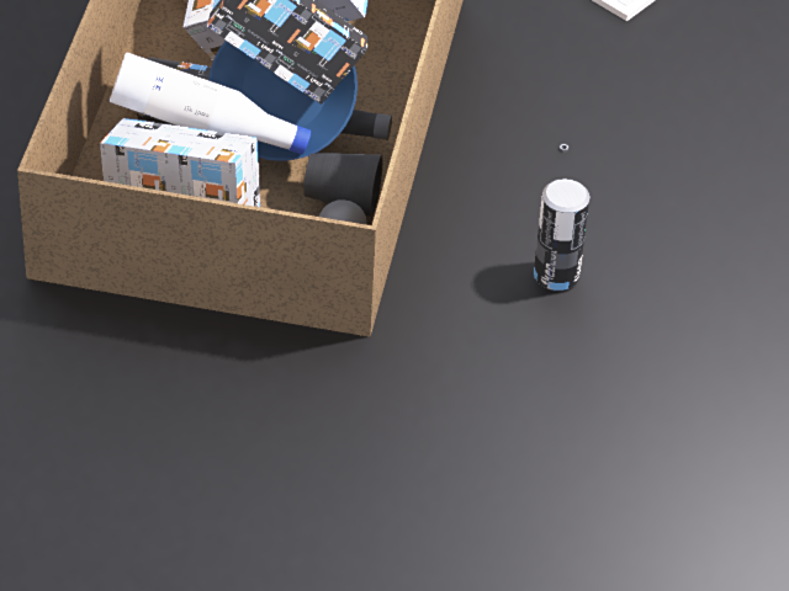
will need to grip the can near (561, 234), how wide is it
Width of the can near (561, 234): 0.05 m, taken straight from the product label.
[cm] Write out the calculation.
Physical span ≈ 5.0 cm, as given
There's nothing to calculate: the width is 5.0 cm.
